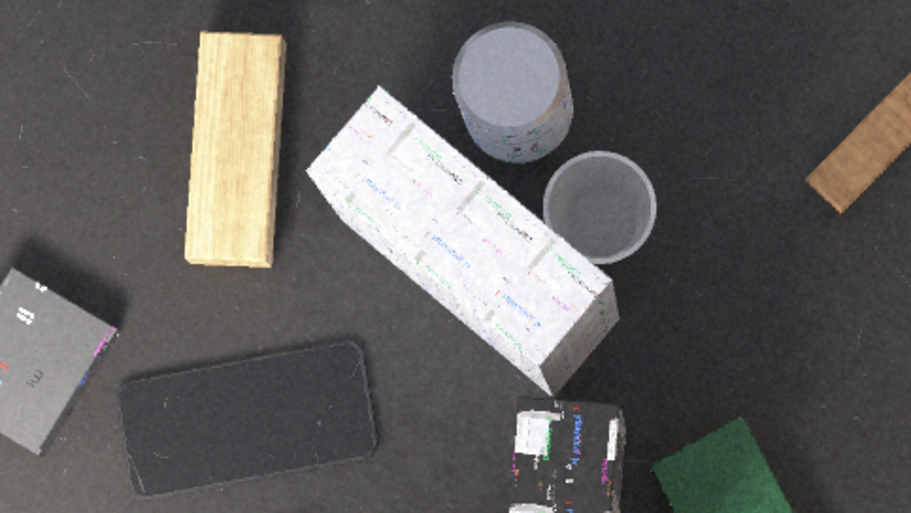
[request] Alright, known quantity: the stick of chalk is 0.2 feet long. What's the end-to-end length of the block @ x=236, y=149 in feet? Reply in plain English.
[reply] Roughly 0.5 feet at its longest.
